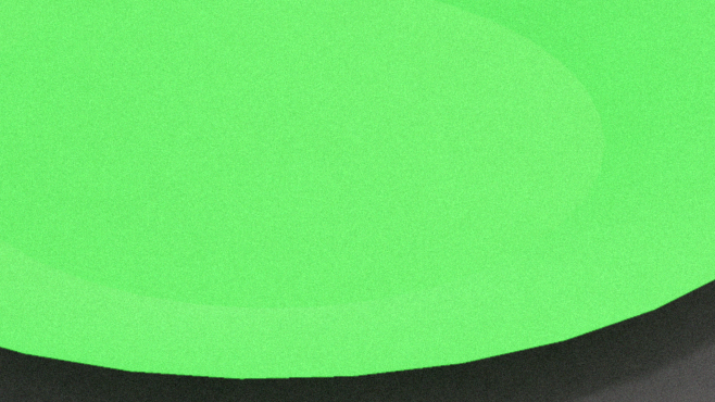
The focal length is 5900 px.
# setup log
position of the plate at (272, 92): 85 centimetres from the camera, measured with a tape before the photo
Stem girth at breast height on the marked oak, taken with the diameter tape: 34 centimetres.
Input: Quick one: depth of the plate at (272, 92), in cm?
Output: 85 centimetres
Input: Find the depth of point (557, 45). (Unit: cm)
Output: approx. 86.1 centimetres
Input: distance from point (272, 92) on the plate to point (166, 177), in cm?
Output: approx. 2.8 centimetres
